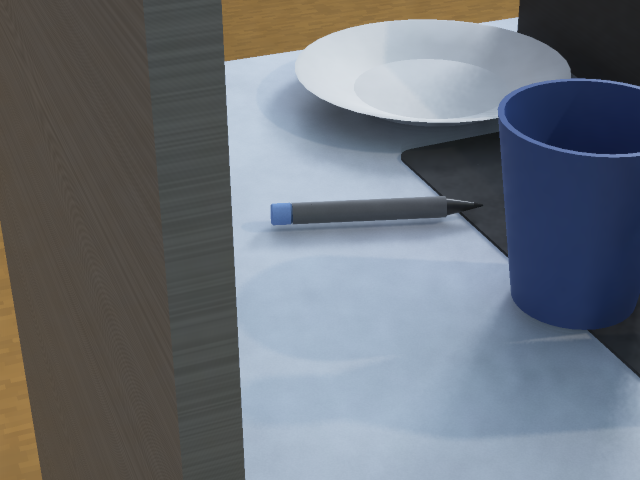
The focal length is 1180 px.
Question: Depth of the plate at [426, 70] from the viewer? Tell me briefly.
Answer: 835 millimeters or so.

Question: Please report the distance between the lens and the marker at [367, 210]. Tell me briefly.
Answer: Roughly 646 millimeters.

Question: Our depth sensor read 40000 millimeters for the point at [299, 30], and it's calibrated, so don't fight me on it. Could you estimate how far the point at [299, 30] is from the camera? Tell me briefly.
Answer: About 3078 millimeters, going by the photo. Is 40000 millimeters a typo?

